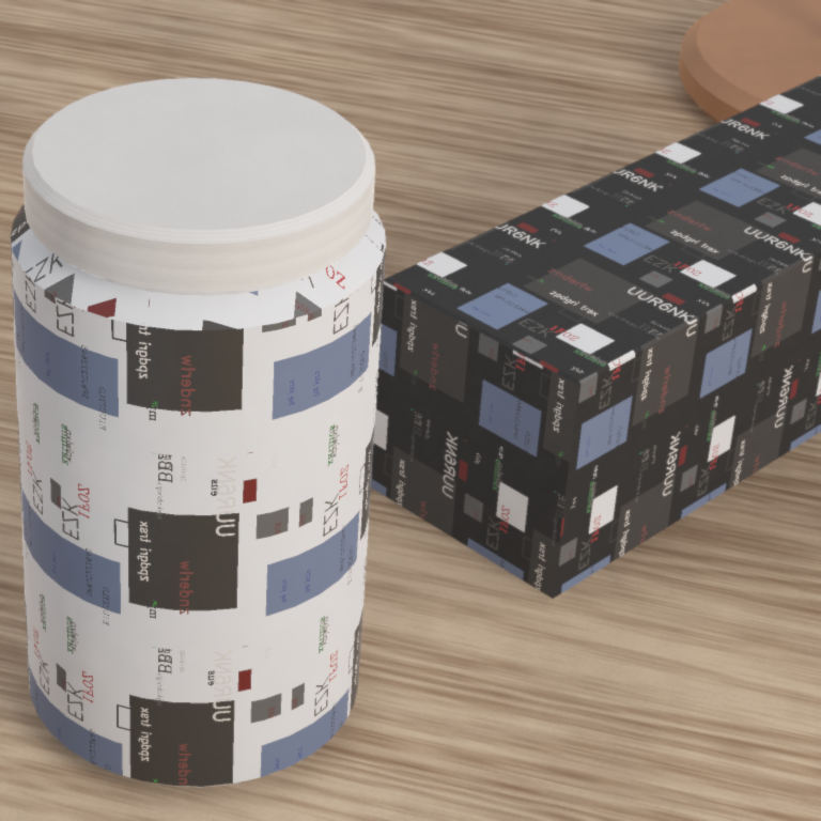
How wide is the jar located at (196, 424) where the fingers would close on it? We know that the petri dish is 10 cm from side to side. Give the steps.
Depth ≈ 50.1 cm
Endpoints: (18, 432), (373, 432)
Size in the image = 373 - 18 = 355 px
Focal length ≈ 2280 px
Physical size = depth × size in the image / focal length = 50.1 × 355 / 2280 = 7.8 cm
